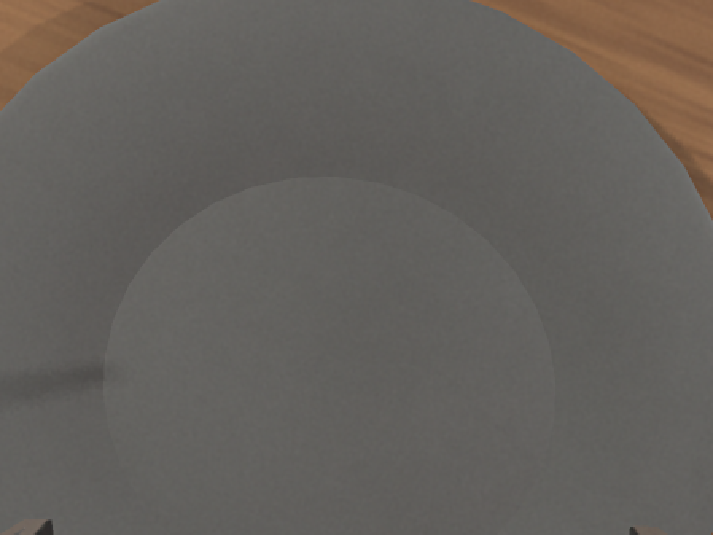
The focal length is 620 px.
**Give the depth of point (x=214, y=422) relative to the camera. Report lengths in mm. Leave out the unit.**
196

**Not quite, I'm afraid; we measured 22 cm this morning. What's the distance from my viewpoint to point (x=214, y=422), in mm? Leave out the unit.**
220

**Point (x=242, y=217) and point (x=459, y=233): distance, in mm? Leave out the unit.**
70

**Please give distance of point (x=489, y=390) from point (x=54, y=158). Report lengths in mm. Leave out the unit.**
157

